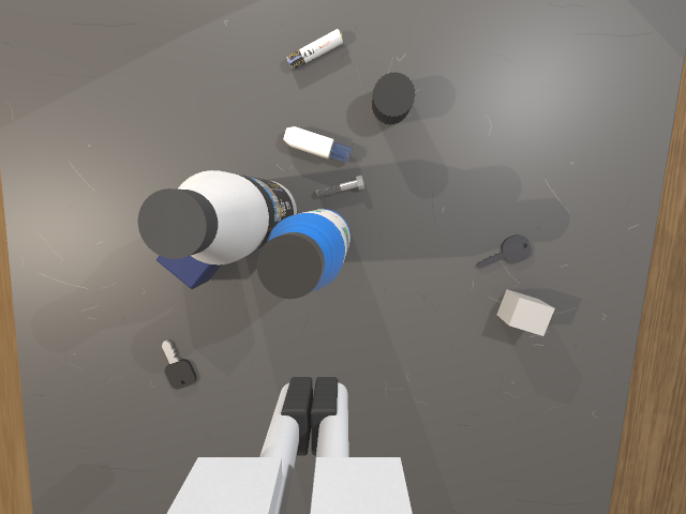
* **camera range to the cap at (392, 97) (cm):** 27
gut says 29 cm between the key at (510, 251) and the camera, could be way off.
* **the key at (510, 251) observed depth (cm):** 30.7
